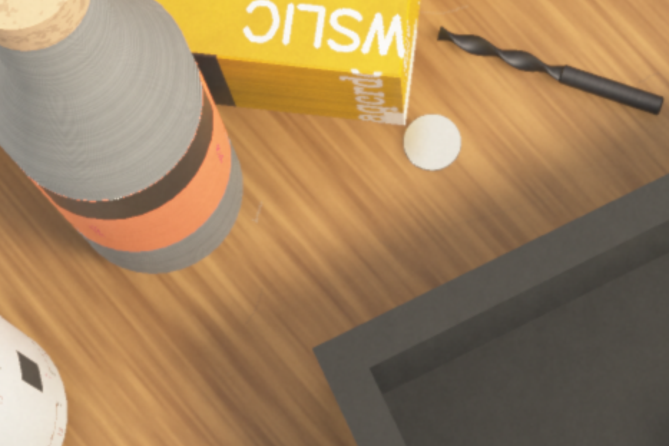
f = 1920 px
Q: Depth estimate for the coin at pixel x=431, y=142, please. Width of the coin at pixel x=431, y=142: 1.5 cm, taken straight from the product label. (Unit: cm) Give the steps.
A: Real span = 1.5 cm (as stated)
Edge pixels: (404, 143), (460, 143)
Span in the image = 460 - 404 = 56 px
Distance = focal length × real span / span in the image = 1920 × 1.5 / 56 = 51.4 cm
